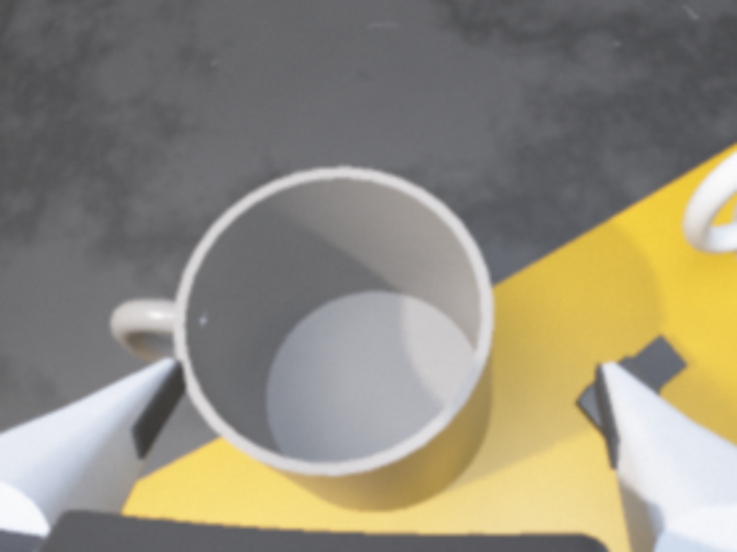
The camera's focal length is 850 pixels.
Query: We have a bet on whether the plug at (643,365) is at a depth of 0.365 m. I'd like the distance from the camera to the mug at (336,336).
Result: 0.324 m
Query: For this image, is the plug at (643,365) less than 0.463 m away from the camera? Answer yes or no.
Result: Yes
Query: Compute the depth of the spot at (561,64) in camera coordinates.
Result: 0.361 m
